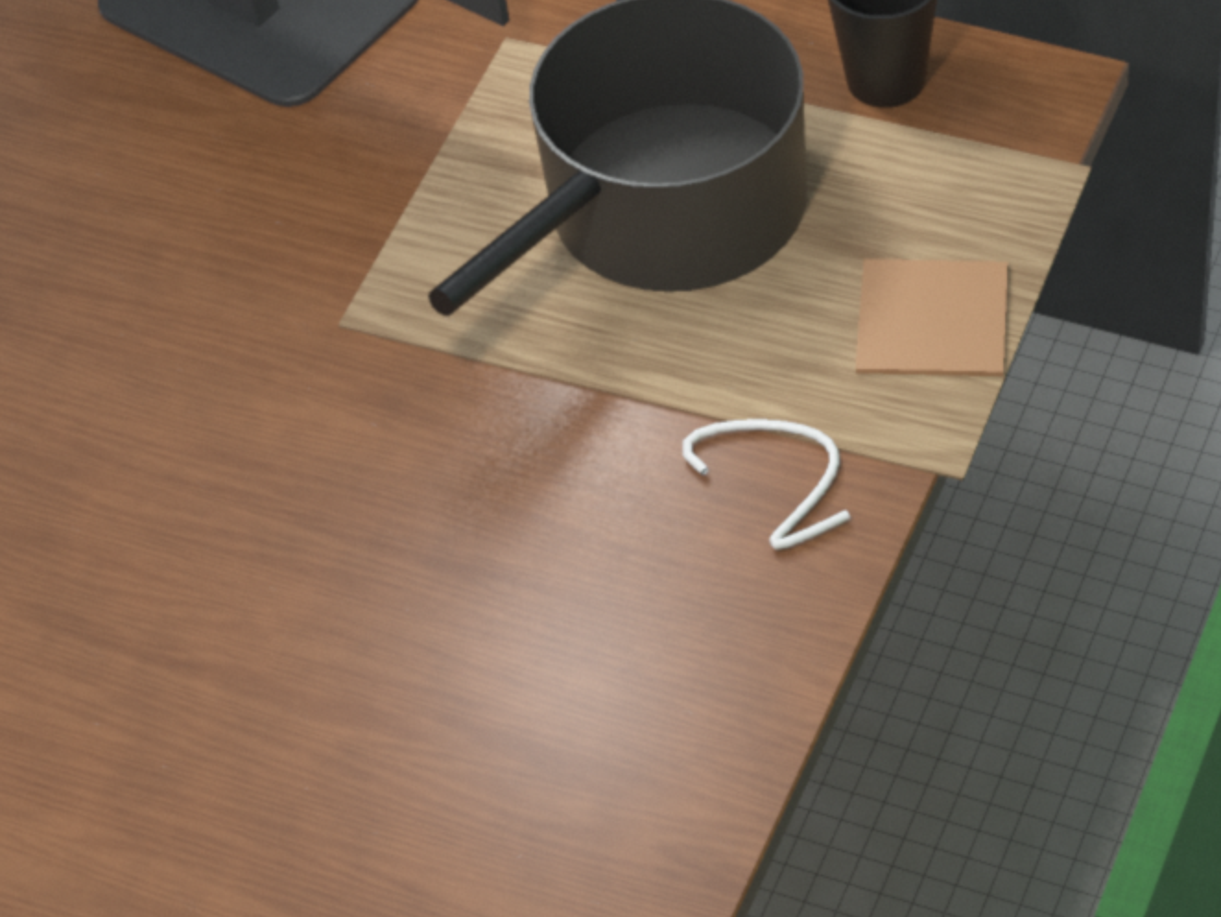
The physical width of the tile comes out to 0.3 ft.
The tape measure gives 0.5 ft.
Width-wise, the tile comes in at 0.5 ft.
